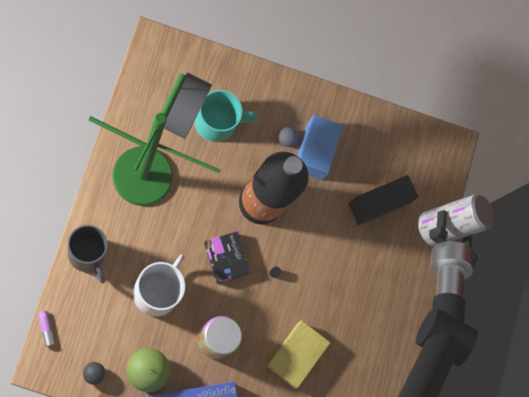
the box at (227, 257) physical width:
7 centimeters
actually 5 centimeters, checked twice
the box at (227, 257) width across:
5 centimeters
